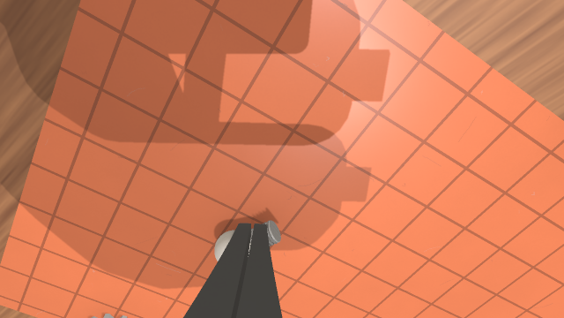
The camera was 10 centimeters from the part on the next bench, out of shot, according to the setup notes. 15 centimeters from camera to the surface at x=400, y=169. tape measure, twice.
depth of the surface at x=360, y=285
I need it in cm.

18.5 centimeters.

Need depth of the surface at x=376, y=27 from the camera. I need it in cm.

12.2 centimeters.

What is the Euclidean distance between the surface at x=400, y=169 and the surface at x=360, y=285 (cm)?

7.1 centimeters.

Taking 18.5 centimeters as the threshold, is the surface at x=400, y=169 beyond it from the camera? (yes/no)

No.

